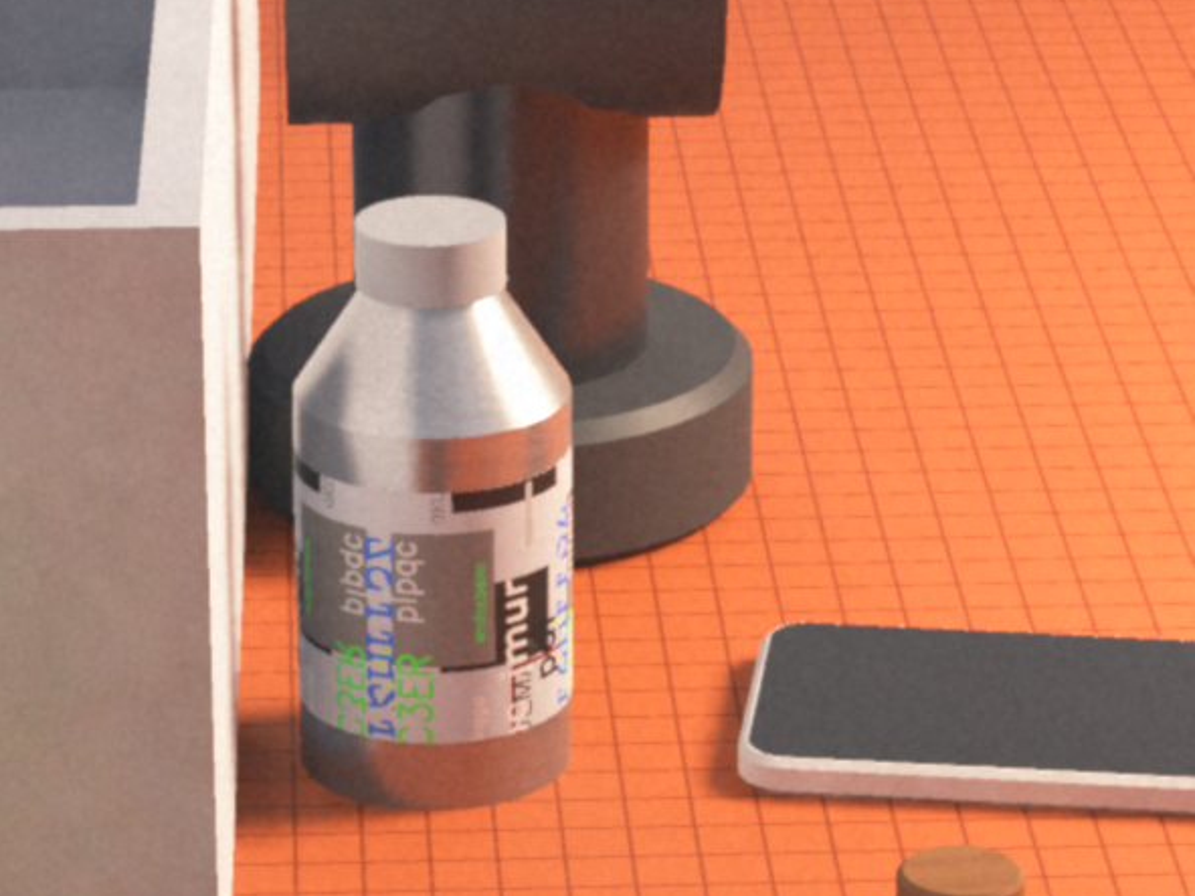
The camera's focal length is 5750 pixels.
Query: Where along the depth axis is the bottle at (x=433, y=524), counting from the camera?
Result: It's about 1135 millimeters away.
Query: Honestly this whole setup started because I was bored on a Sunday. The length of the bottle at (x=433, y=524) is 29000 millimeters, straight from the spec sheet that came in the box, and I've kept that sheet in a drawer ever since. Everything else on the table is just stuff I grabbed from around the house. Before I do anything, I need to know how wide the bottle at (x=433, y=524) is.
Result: I'd put it at 55 millimeters.
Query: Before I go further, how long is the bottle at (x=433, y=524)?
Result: It looks closer to 123 millimeters, so I'd double-check that 29000 millimeters.
